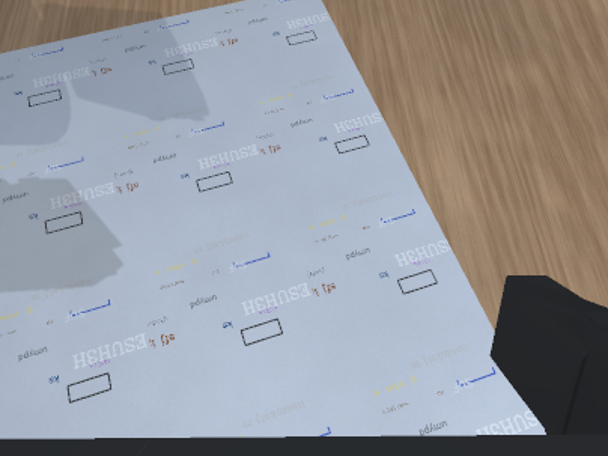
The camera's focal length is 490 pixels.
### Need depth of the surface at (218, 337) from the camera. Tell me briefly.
The surface at (218, 337) sits 172 mm from the camera.

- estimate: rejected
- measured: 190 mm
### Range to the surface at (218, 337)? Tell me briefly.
The depth of the surface at (218, 337) is 190 mm.

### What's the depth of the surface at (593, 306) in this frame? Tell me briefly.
In camera coordinates, the surface at (593, 306) has a depth of 108 mm.

